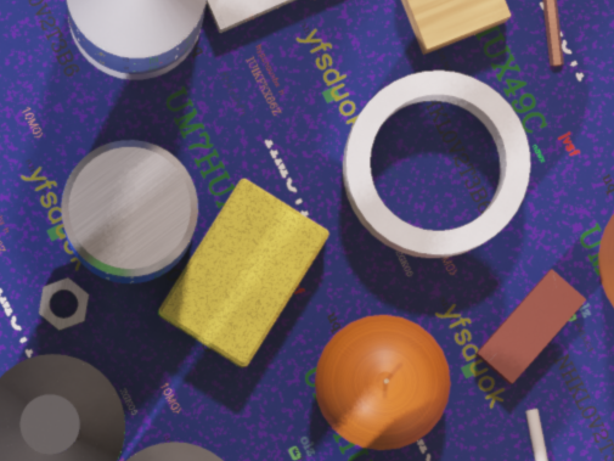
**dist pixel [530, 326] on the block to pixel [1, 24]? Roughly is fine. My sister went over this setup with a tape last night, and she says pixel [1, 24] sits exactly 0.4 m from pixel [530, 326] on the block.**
0.4 m.

